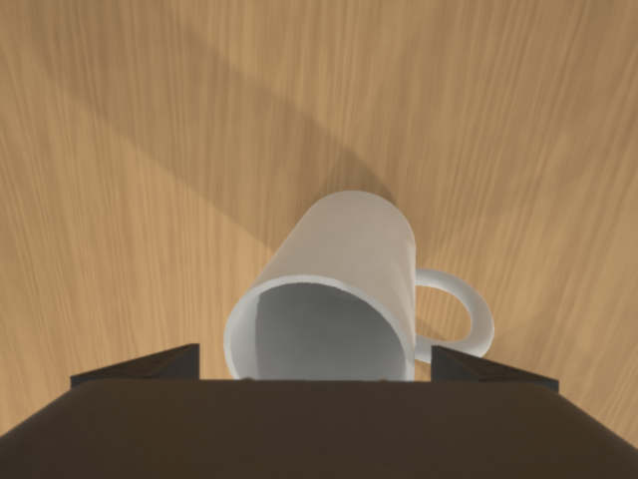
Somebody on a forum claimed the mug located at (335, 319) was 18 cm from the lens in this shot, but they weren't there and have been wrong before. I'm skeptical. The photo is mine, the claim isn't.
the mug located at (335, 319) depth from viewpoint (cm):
26
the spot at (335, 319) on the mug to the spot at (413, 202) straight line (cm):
9
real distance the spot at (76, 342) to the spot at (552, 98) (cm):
39
